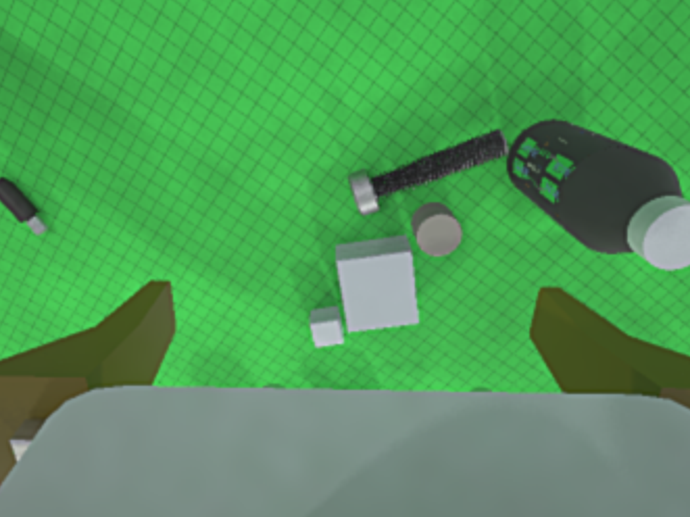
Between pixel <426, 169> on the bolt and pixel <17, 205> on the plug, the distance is 29 cm.
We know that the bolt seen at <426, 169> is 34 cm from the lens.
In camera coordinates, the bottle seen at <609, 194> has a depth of 25 cm.
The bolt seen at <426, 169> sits 34 cm from the camera.
